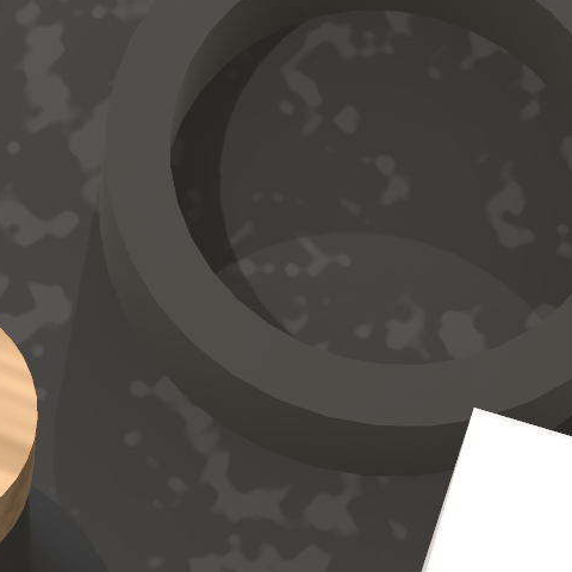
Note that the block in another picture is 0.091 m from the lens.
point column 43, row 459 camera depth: 0.799 m
